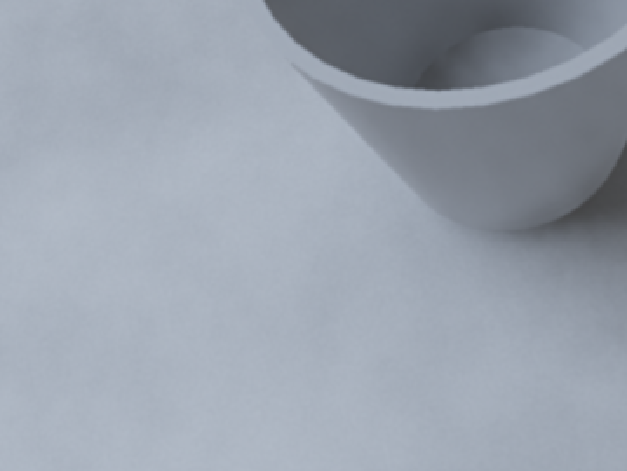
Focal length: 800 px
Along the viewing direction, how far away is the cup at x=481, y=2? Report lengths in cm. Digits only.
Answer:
20.2
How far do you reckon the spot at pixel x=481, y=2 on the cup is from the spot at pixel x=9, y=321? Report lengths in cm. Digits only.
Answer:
14.9
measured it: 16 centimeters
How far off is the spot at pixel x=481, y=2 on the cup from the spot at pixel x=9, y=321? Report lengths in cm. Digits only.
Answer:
16
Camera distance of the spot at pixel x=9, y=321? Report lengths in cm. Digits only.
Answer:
24.1
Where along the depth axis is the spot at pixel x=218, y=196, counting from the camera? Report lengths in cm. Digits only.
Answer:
23.6
